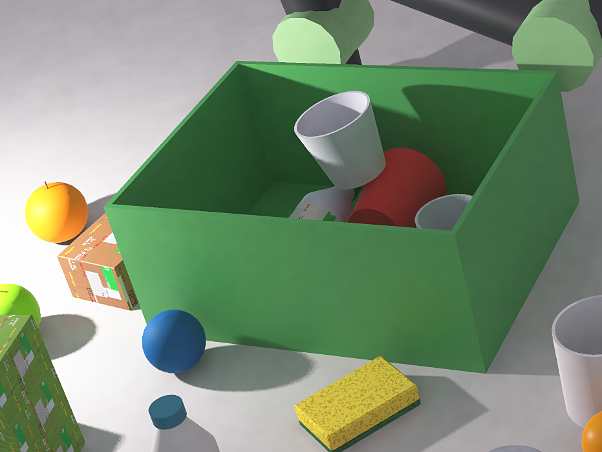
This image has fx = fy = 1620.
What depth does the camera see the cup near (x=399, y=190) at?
The camera is 178 centimetres from the cup near (x=399, y=190).
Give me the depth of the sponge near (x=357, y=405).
About 157 centimetres from the camera.
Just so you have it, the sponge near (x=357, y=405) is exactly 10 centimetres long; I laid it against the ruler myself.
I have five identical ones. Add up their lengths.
That would be 50 centimetres.
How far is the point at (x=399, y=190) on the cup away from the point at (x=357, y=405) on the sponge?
It comes to 27 centimetres.
